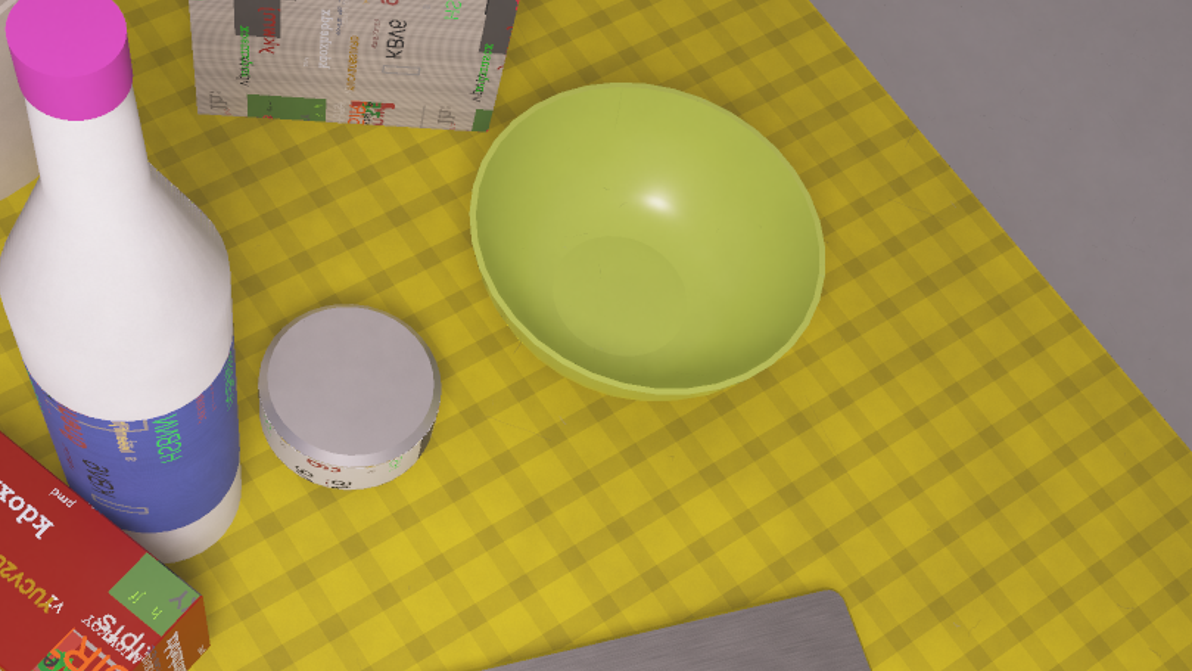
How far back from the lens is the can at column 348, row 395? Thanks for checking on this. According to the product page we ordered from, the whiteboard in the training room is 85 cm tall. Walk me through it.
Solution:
Real span ≈ 8.3 cm
Opposite edges: (260, 396), (439, 396)
Span in pixels = 439 - 260 = 179 px
Focal length ≈ 1310 px
Depth = focal length * real span / span in pixels = 1310 * 8.3 / 179 = 60.7 cm
